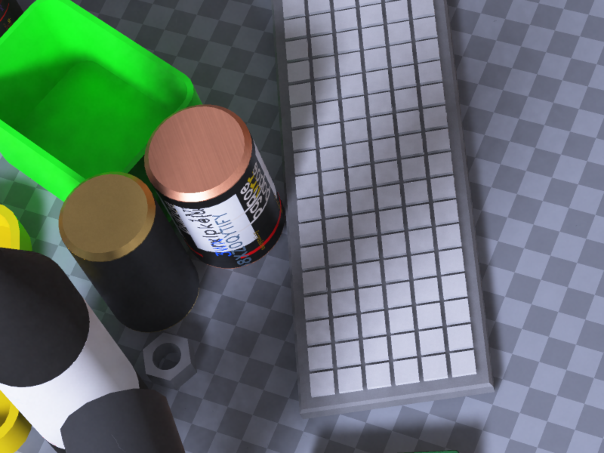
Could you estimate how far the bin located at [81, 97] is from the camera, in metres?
1.47 m
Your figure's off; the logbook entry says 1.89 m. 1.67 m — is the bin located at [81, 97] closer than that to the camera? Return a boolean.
false
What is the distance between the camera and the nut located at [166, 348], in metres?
1.74 m
